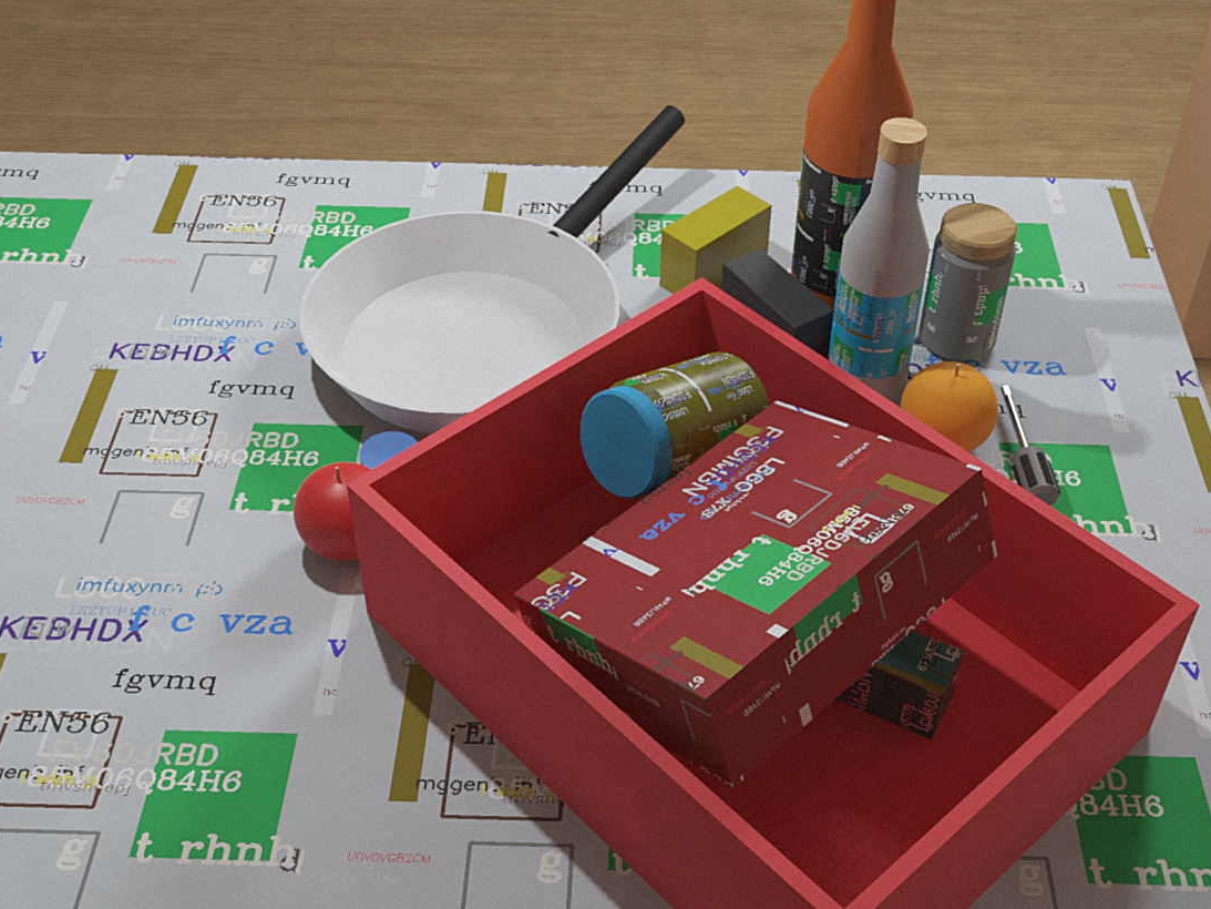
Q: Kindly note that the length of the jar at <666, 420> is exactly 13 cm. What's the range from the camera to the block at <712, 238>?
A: It's 133.8 cm away.
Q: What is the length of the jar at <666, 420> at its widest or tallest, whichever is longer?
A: Based on your figure, 13 cm.
